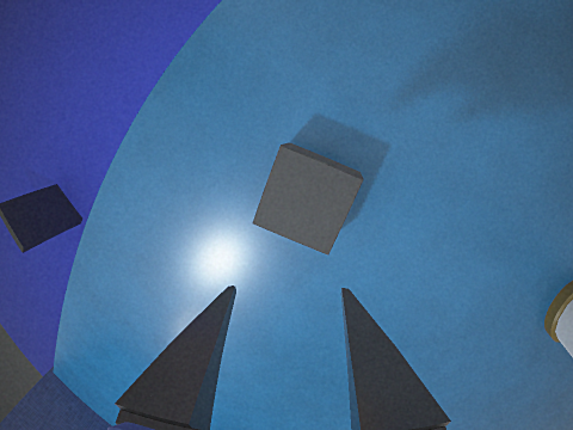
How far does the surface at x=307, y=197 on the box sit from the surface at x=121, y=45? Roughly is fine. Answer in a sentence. The direct distance between the surface at x=307, y=197 on the box and the surface at x=121, y=45 works out to 55 inches.
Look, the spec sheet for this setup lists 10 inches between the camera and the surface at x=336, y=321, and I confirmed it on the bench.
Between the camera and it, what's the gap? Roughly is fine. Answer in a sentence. Along the camera's viewing axis, the surface at x=336, y=321 is 10 inches out.
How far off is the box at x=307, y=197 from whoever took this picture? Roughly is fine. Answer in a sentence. Relative to the camera, the box at x=307, y=197 sits at a depth of 7 inches.
